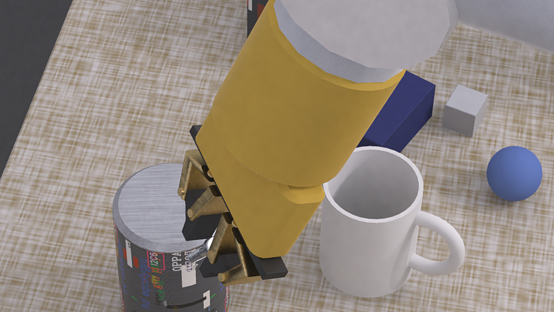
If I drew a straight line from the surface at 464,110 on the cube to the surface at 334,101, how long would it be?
46.1 cm
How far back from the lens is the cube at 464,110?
123.8 cm
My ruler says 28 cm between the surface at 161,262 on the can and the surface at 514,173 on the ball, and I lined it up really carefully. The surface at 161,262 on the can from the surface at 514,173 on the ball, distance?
28 cm
